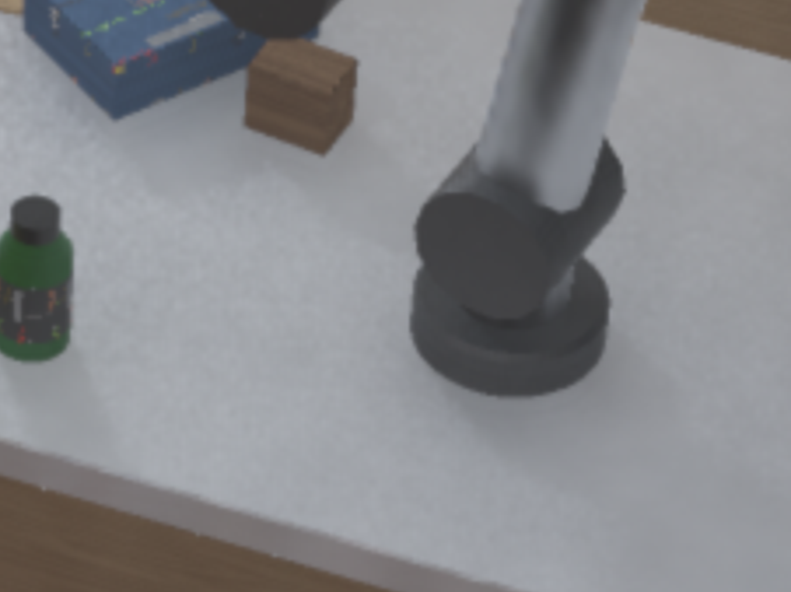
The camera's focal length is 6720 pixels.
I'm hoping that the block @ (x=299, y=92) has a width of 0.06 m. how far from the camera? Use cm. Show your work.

Actual size ≈ 6.6 cm
Opposite edges: (250, 74), (352, 111)
Size in the image = sqrt((352 - 250)^2 + (111 - 74)^2) = 109 px
Depth = focal length * actual size / size in the image = 6720 * 6.6 / 109 = 406.9 cm
